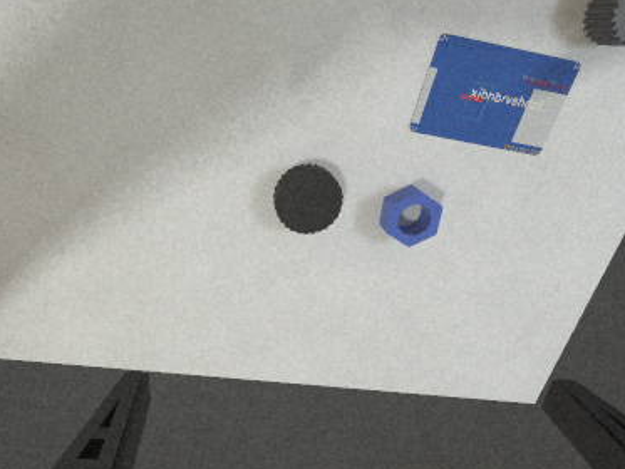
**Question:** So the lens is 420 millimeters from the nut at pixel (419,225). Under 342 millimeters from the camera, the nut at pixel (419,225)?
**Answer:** No.

